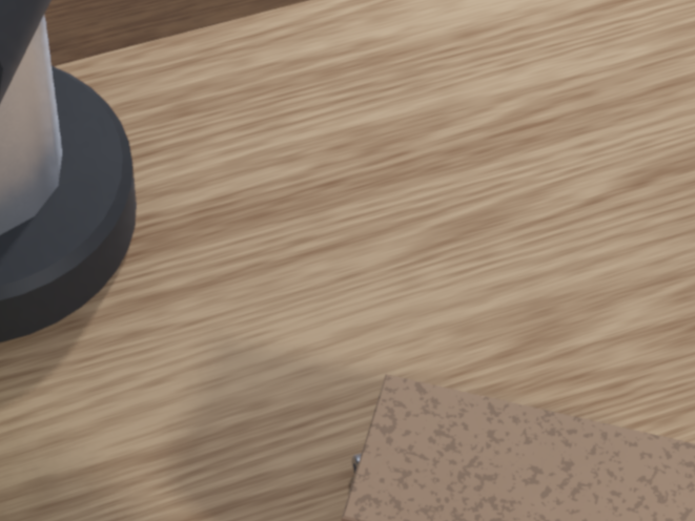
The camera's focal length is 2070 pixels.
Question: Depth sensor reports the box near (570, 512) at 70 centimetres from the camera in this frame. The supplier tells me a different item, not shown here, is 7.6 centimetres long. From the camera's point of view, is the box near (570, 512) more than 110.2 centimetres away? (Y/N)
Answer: N

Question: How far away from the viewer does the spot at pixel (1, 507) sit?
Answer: About 78.7 centimetres

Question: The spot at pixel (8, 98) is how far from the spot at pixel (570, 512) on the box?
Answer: About 26 centimetres

